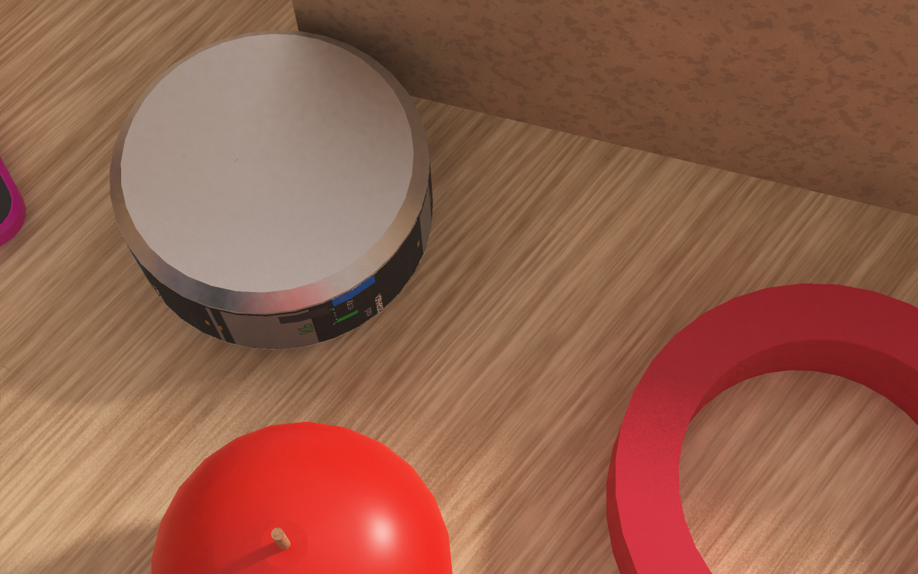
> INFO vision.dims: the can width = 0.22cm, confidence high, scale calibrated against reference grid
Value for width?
Roughly 8.3cm. The 0.22cm figure must have the wrong number or unit.
